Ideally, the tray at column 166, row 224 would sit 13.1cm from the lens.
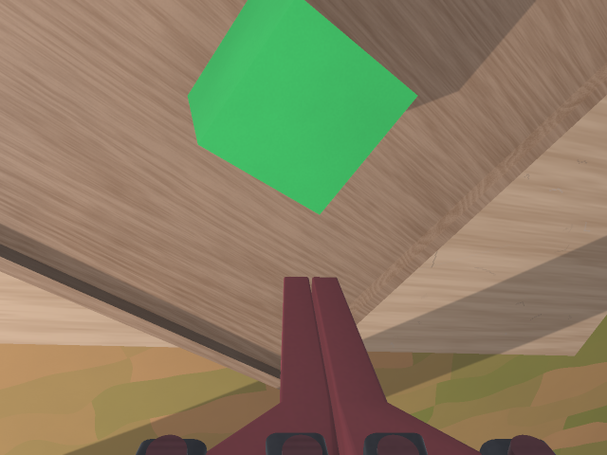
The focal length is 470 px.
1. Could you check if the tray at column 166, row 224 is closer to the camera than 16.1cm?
no
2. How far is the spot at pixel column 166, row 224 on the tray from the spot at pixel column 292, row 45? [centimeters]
about 11cm
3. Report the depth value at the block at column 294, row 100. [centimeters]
about 14.5cm
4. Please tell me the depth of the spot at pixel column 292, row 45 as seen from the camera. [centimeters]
about 13.6cm
